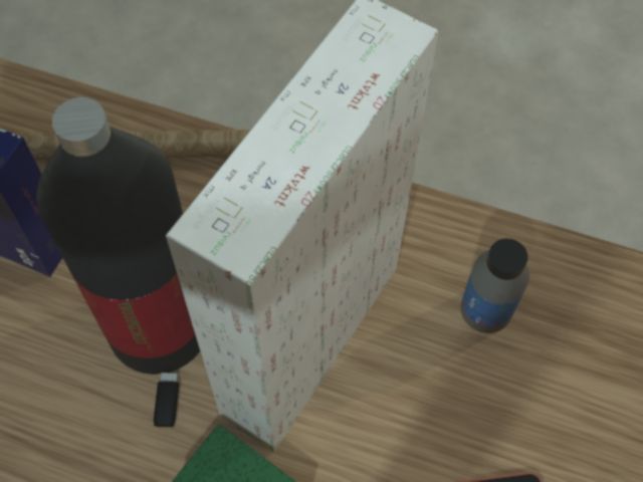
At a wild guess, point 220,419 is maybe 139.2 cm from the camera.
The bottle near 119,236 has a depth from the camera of 58.5 cm.
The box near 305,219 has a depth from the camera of 50.6 cm.
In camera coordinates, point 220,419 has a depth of 77.7 cm.
